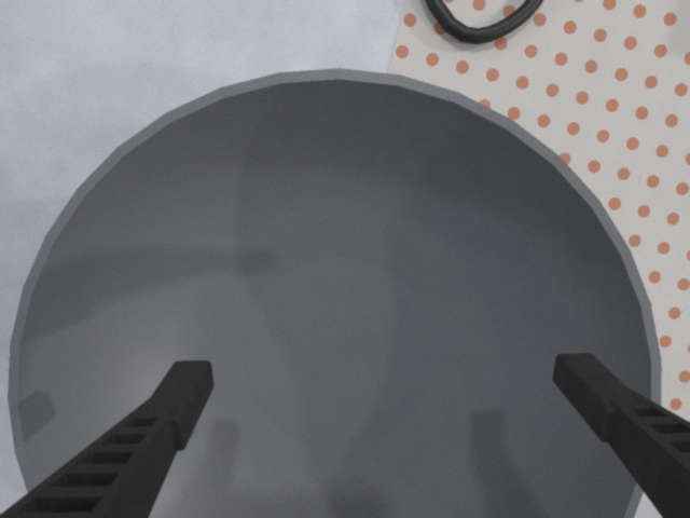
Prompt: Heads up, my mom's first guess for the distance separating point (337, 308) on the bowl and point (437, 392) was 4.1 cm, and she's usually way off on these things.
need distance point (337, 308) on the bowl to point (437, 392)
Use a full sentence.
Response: Point (337, 308) on the bowl and point (437, 392) are 5.5 cm apart.

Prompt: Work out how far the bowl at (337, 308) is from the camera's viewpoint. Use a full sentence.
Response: In camera coordinates, the bowl at (337, 308) has a depth of 17.7 cm.

